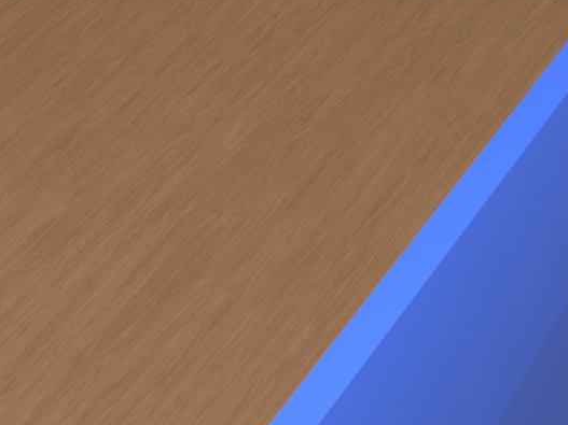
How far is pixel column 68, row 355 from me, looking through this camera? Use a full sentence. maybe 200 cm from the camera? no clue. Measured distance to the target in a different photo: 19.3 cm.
The depth of pixel column 68, row 355 is 222.4 cm.
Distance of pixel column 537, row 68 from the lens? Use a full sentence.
The distance between the lens and pixel column 537, row 68 is 265 cm.
